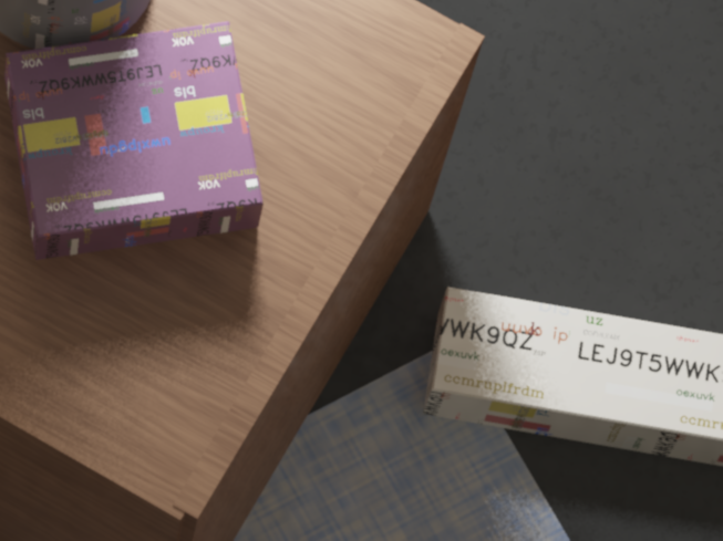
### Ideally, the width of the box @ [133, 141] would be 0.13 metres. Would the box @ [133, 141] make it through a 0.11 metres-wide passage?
yes

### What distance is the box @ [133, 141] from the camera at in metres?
1.81

